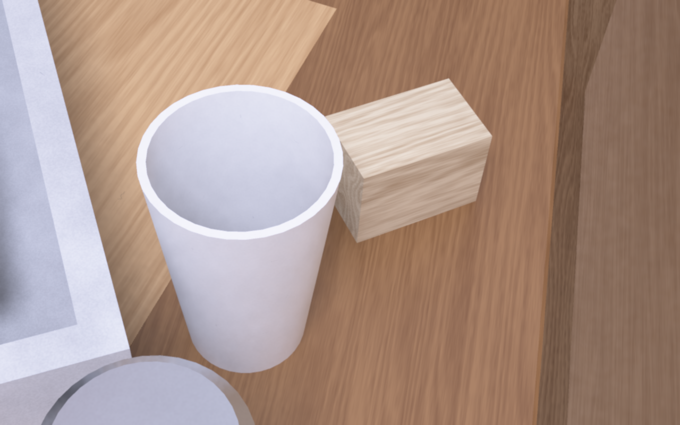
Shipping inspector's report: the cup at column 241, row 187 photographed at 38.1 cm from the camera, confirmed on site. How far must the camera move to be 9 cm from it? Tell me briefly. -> That would be 29.1 cm.
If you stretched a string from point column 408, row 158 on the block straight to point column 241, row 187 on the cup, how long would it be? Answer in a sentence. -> The 3D distance between point column 408, row 158 on the block and point column 241, row 187 on the cup comes to 7.3 cm.
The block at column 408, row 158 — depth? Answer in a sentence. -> Measured from the camera, the block at column 408, row 158 is 41 cm away.
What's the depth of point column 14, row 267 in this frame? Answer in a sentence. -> Along the camera's viewing axis, point column 14, row 267 is 41.5 cm out.
